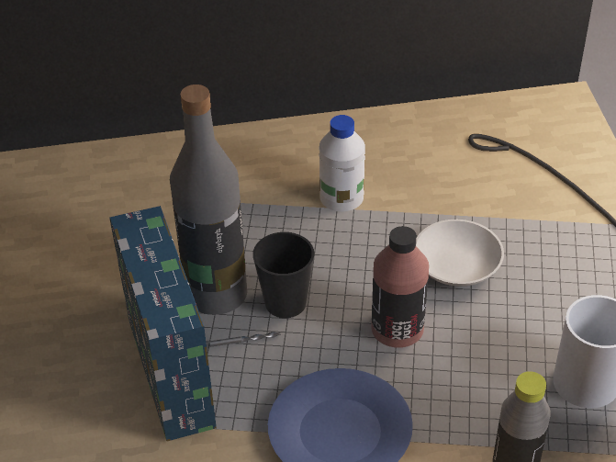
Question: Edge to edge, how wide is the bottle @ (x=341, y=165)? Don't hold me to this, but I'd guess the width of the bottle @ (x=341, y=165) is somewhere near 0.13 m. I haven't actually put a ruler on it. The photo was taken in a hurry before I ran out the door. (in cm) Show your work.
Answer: Depth ≈ 156.2 cm
Edge pixels: (319, 163), (364, 163)
Apparent size = 364 − 319 = 45 px
Focal length ≈ 1240 px
Actual size = depth × apparent size / focal length = 156.2 × 45 / 1240 = 5.7 cm
